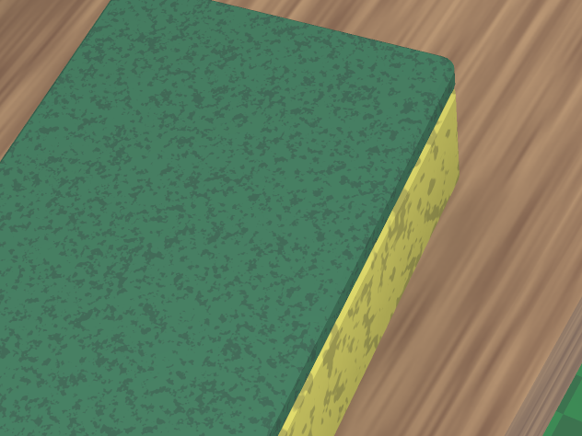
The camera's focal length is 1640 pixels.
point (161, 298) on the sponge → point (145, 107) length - 1.7 inches
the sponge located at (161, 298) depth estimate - 11 inches
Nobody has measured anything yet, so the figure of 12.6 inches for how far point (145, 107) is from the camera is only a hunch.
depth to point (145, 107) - 12.1 inches
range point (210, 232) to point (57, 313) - 1.2 inches
